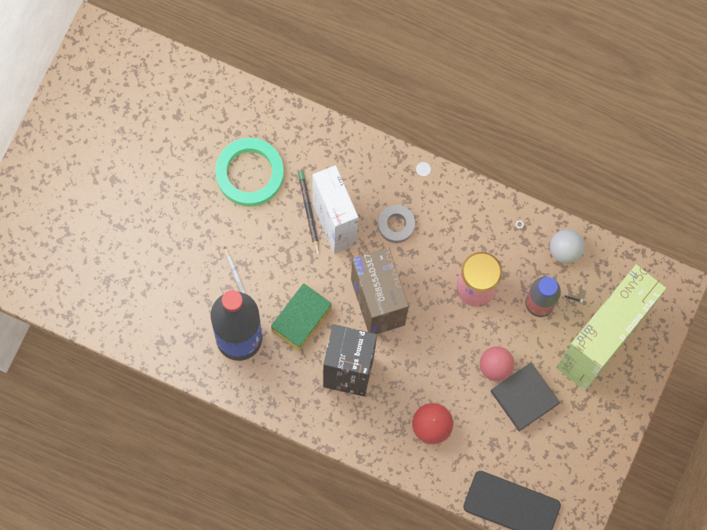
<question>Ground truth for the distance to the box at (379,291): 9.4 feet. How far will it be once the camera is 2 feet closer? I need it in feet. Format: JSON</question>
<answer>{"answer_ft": 7.4}</answer>
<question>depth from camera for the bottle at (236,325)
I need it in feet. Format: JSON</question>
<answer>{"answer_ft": 9.2}</answer>
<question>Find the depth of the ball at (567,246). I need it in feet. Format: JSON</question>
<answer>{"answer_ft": 9.7}</answer>
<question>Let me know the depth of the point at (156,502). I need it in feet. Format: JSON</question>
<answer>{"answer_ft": 11.8}</answer>
